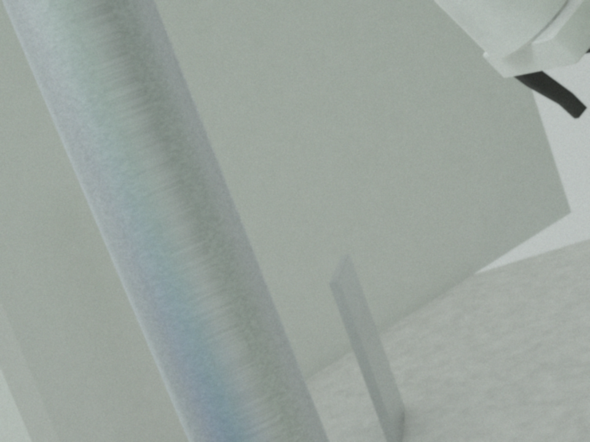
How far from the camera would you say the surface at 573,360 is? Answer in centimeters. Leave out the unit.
310
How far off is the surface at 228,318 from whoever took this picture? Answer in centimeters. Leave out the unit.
27
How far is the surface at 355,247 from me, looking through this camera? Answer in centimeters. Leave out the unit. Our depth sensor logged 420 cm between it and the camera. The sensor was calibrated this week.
420
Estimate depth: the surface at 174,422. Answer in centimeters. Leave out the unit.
354
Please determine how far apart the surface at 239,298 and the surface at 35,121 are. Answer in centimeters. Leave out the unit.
322
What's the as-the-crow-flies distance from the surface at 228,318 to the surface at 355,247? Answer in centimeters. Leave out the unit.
394
